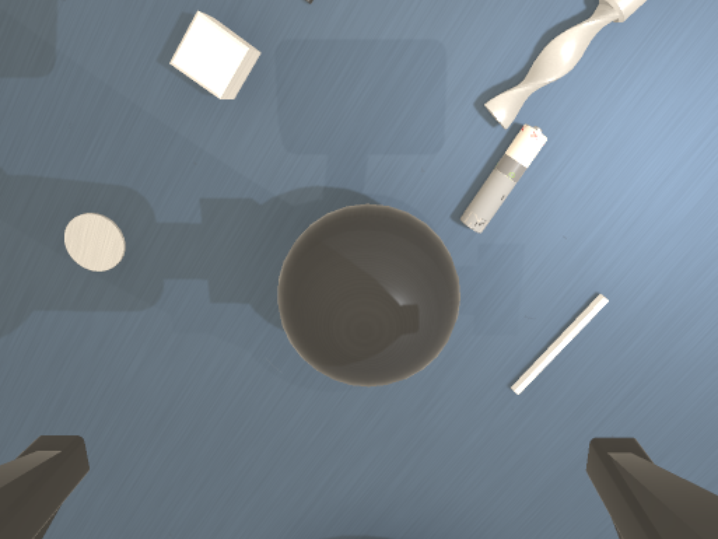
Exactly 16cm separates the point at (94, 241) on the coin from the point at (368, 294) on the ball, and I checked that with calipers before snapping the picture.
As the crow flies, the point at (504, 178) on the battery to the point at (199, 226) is 15cm.
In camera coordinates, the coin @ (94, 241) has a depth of 29cm.
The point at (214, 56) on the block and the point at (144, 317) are 14cm apart.
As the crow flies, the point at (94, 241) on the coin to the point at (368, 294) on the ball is 16cm.
